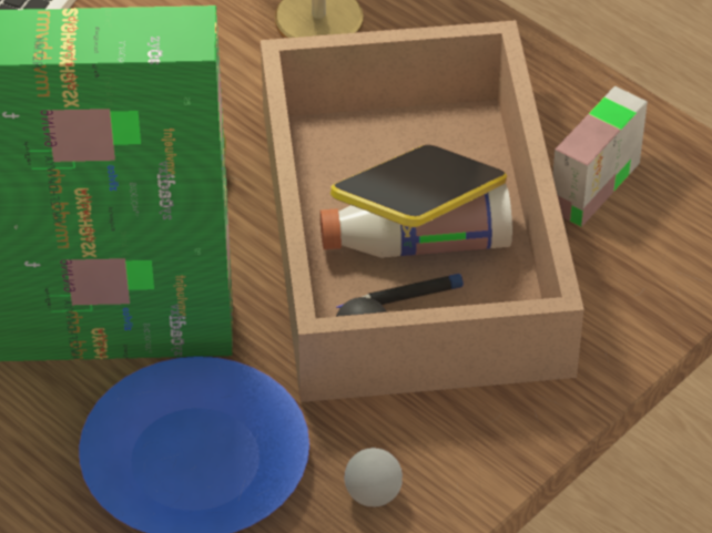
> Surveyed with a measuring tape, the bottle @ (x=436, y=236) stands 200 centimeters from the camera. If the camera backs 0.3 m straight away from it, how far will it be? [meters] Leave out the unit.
2.3
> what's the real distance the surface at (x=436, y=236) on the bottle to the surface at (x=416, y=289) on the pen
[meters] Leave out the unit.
0.05
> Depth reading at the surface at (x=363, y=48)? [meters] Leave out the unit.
2.09
